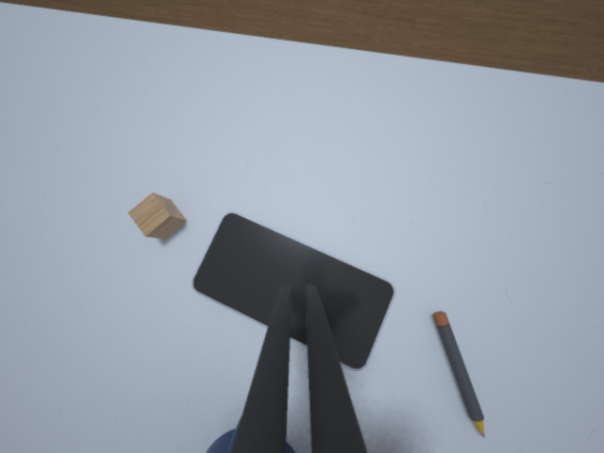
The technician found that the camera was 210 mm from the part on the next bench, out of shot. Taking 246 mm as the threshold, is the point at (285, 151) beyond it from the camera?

no

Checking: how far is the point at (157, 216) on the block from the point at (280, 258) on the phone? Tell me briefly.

Roughly 97 mm in a straight line.

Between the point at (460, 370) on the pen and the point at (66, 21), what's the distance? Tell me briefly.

They're about 458 mm apart.

